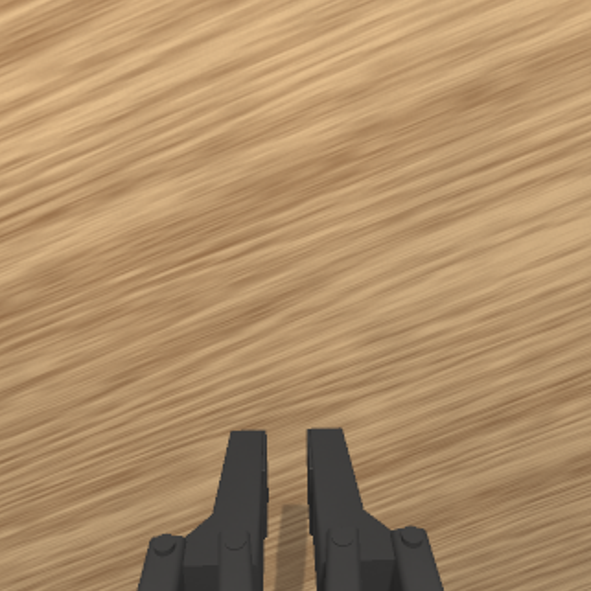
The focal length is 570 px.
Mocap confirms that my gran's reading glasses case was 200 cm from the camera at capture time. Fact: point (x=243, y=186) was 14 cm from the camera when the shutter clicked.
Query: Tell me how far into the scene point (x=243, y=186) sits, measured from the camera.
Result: 14 cm.
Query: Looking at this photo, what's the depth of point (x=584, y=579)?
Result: 25.5 cm.
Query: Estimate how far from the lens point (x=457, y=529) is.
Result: 22.5 cm.
